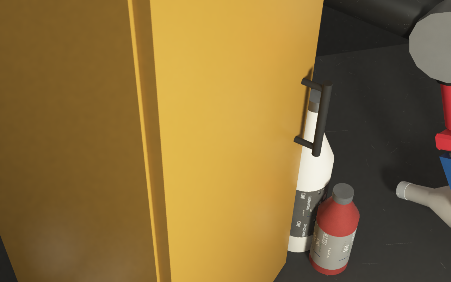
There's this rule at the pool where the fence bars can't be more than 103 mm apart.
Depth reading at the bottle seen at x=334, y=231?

920 mm

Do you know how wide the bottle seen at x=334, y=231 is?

60 mm

